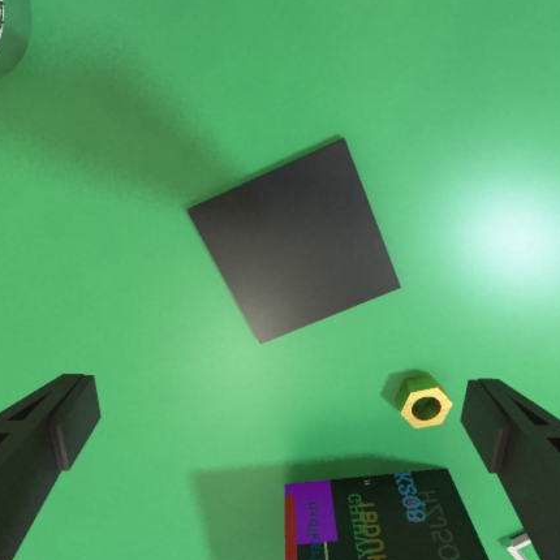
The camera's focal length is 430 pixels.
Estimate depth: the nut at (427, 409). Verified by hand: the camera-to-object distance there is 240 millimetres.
240 millimetres.

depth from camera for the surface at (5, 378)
238 millimetres.

